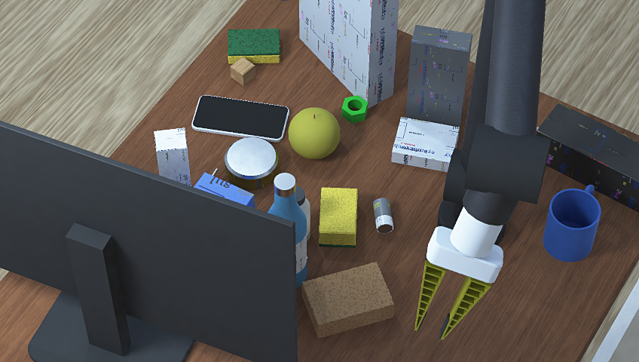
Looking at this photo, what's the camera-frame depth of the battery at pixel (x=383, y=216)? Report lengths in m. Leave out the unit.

2.33

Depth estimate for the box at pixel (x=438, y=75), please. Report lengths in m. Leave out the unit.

2.37

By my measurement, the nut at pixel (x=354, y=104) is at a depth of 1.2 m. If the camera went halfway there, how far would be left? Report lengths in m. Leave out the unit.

0.6

